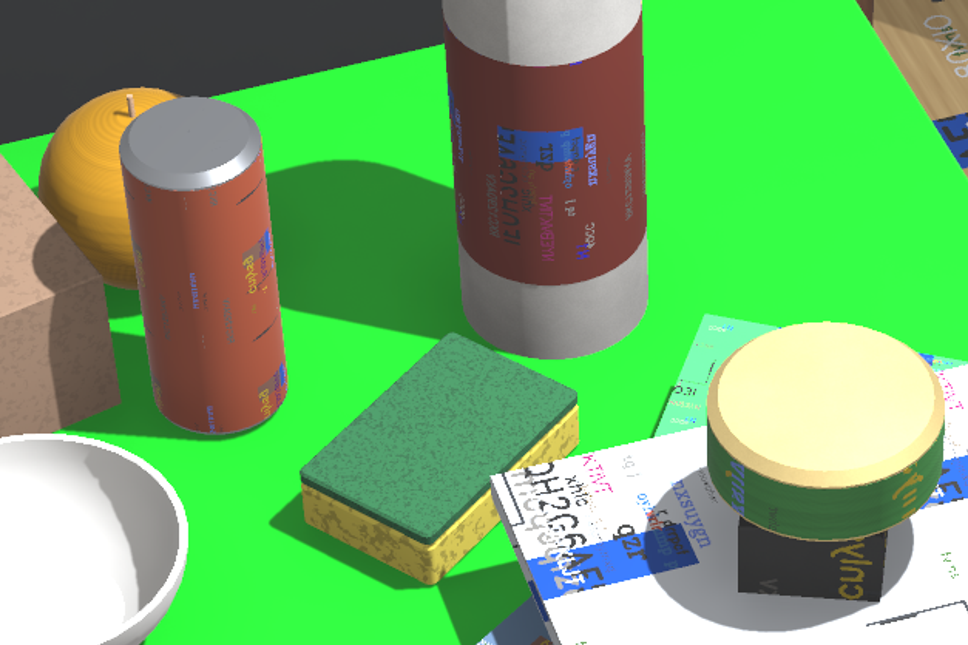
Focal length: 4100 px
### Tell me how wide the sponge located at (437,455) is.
The width of the sponge located at (437,455) is 0.07 m.

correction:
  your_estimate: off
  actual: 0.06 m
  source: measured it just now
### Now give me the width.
The sponge located at (437,455) measures 0.06 m across.

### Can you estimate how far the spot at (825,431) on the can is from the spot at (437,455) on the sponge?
The vector from the spot at (437,455) on the sponge to the spot at (825,431) on the can has a length of 0.17 m.

